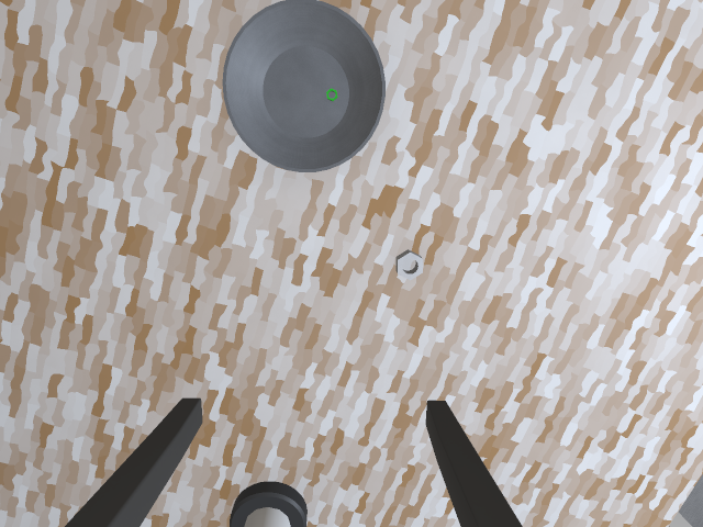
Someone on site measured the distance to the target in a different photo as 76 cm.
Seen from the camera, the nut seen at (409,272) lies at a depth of 43 cm.
